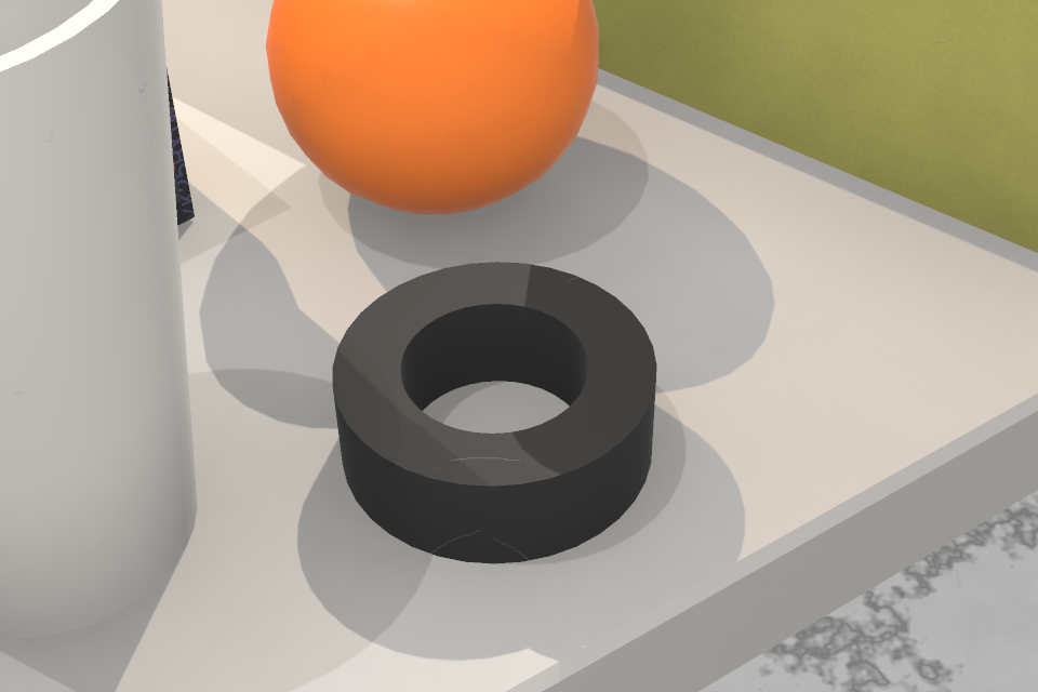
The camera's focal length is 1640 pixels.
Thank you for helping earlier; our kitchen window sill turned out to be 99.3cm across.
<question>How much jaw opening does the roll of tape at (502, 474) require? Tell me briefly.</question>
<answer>Something like 5.2cm.</answer>
